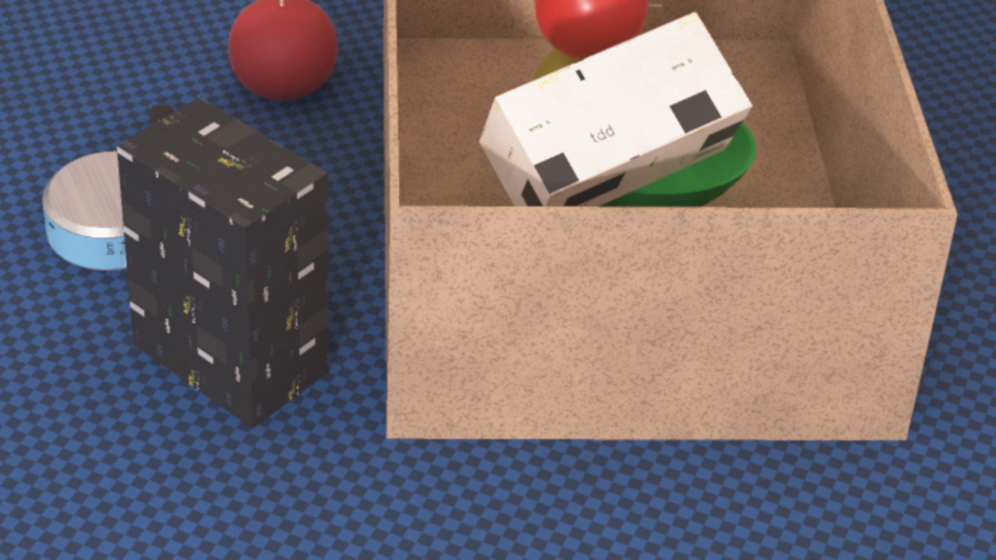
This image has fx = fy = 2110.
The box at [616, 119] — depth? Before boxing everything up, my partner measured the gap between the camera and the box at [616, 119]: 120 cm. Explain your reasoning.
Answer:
Depth = 120.0 cm (from the question)
So the depth is 120.0 cm.
